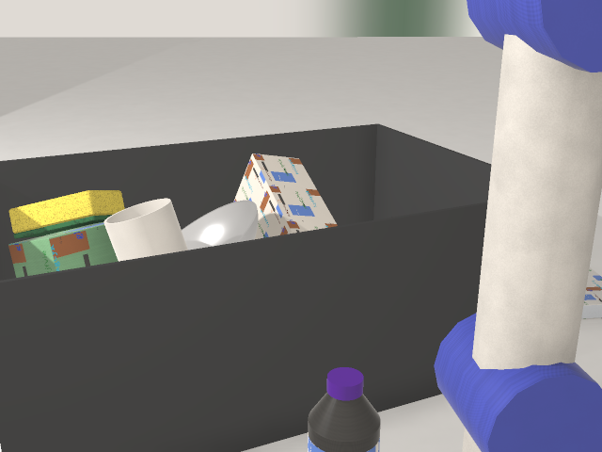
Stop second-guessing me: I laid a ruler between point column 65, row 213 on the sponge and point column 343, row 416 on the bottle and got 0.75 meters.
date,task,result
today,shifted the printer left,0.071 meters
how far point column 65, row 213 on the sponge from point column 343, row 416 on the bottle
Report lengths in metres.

As the crow flies, point column 65, row 213 on the sponge to point column 343, row 416 on the bottle is 0.75 meters.

